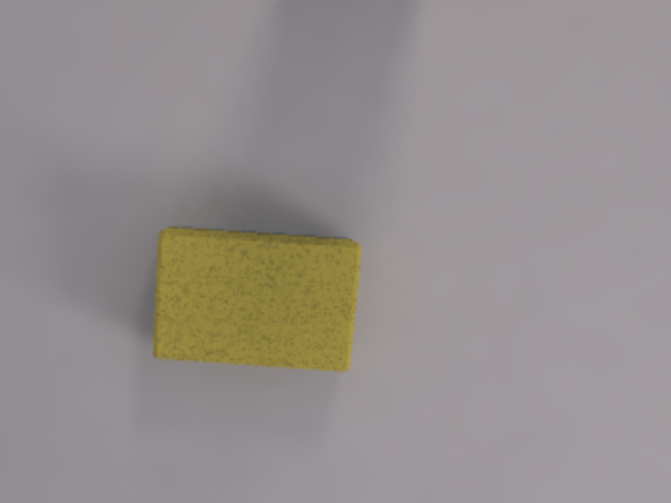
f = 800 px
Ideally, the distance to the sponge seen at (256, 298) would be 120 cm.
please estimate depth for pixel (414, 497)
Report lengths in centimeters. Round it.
About 39 cm
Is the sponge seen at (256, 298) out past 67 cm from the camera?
No
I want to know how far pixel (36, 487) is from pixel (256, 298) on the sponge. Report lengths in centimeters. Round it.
About 15 cm
